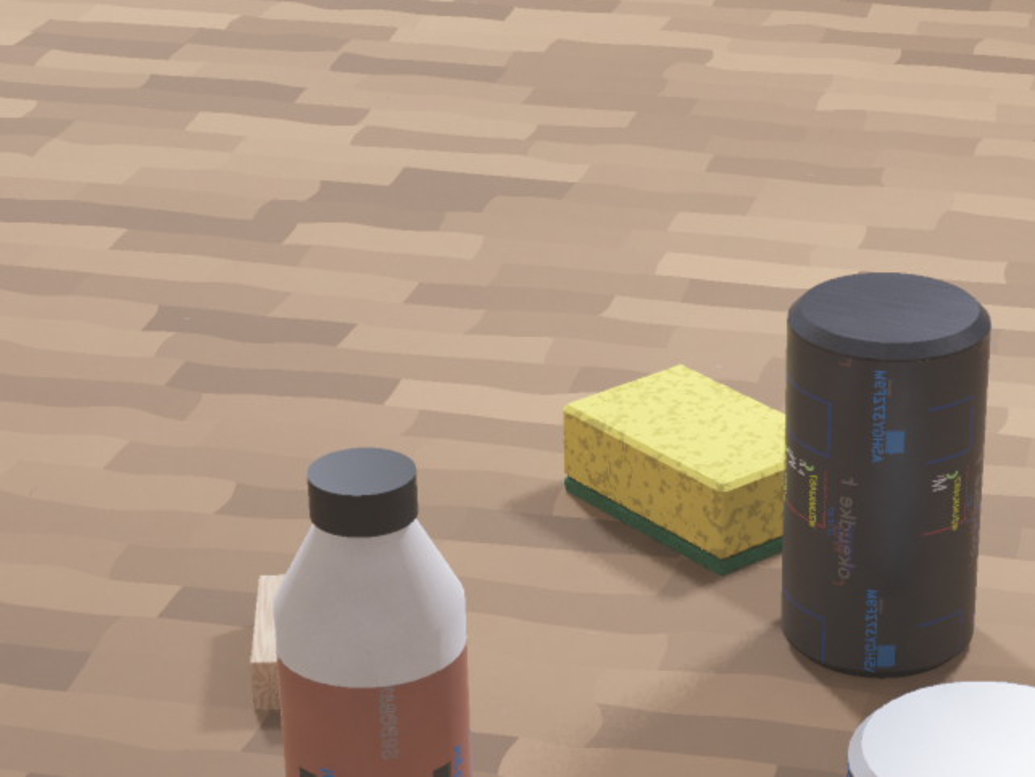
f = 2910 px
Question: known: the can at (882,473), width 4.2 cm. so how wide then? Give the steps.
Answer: Actual span = 4.2 cm (given)
No estimate is needed, so the answer is 4.2 cm.
